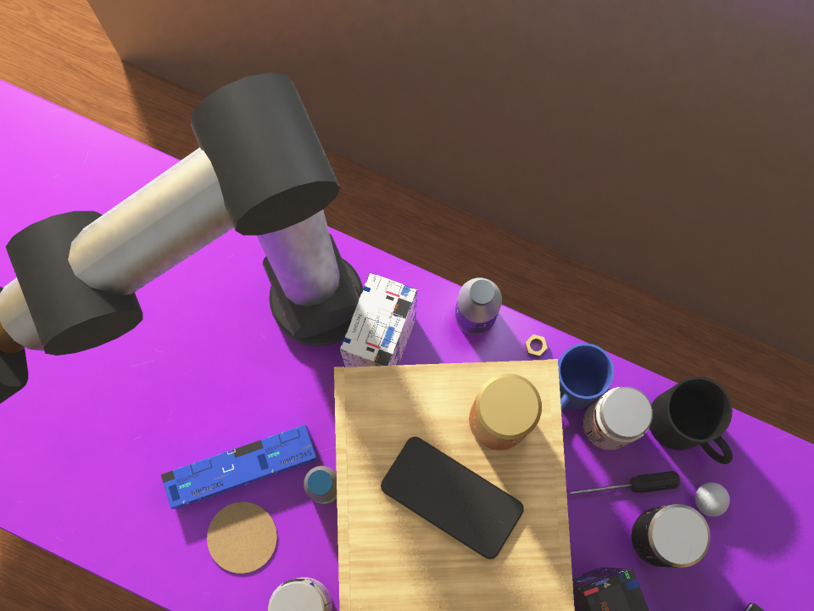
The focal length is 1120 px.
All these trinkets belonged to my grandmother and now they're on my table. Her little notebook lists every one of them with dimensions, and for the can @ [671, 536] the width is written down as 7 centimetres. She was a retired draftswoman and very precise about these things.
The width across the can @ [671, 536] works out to 7 centimetres.
